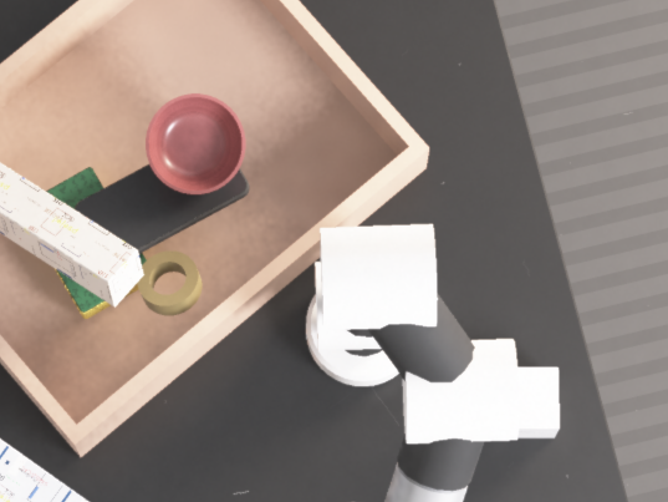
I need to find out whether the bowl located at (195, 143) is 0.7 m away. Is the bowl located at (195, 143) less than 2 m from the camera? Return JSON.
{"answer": false}

